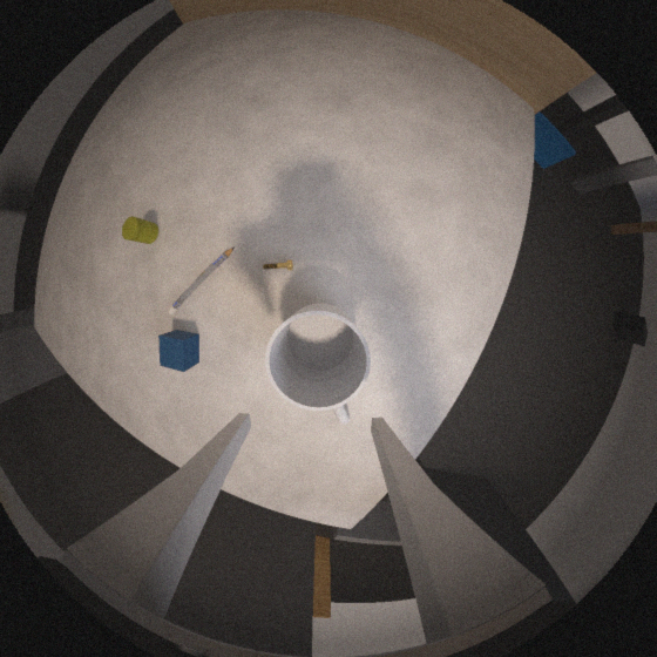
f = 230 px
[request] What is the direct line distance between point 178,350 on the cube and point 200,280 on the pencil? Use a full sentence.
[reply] Going straight from point 178,350 on the cube to point 200,280 on the pencil covers 8.2 centimetres.
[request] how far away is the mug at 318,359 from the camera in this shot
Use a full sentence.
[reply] The scene depth at the mug at 318,359 is 25.6 centimetres.
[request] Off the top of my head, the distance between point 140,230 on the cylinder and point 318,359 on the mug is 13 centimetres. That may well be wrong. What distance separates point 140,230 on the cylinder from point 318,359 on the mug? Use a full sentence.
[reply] Point 140,230 on the cylinder and point 318,359 on the mug are 26.9 centimetres apart.
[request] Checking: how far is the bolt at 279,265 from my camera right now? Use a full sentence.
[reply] The camera sees the bolt at 279,265 at a depth of 23.3 centimetres.
